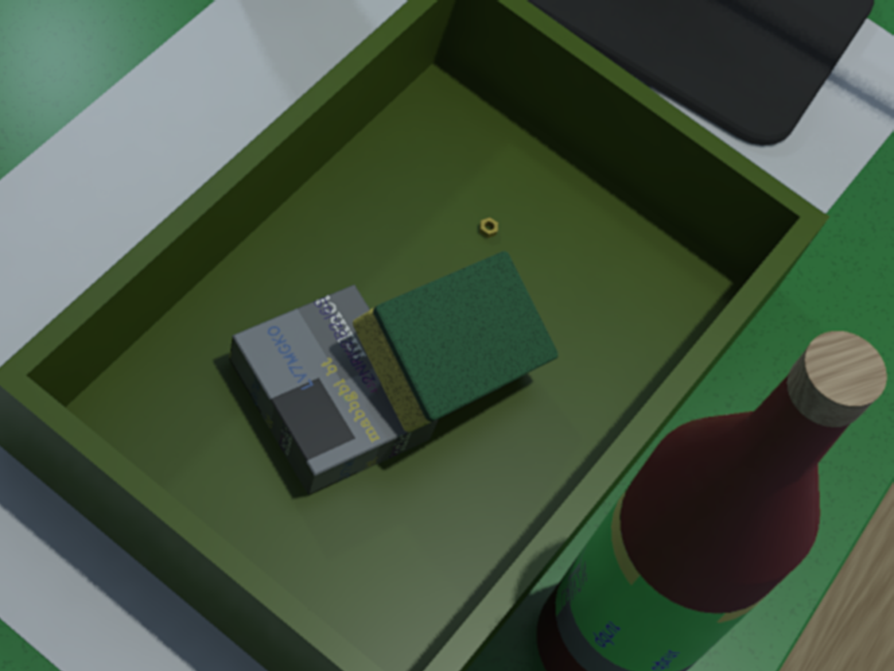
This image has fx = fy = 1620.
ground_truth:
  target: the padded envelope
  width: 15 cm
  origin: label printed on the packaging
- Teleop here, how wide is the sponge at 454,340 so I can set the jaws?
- 6.5 cm
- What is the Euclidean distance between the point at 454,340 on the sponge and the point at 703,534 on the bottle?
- 22.5 cm
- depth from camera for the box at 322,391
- 84.7 cm
